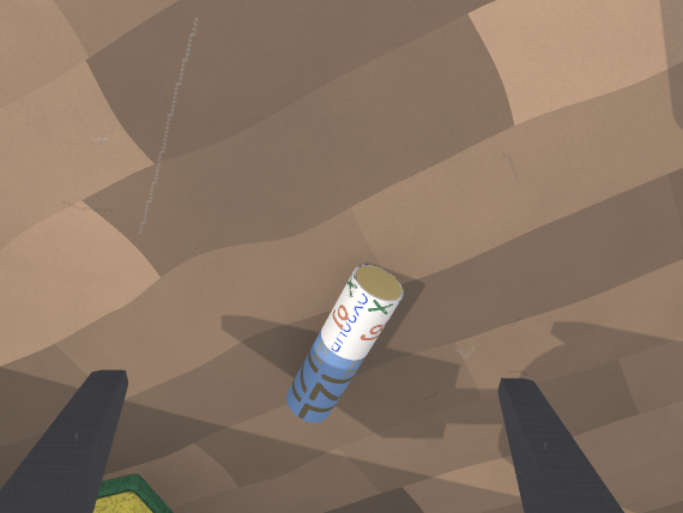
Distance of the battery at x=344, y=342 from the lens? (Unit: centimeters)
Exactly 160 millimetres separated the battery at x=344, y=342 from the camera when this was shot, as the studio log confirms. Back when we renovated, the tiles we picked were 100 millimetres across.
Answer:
That's 16 cm.
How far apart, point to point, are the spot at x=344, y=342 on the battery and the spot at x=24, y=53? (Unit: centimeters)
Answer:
I get 10.2 cm.
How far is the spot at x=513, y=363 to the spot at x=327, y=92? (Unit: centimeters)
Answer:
It comes to 10.4 cm.
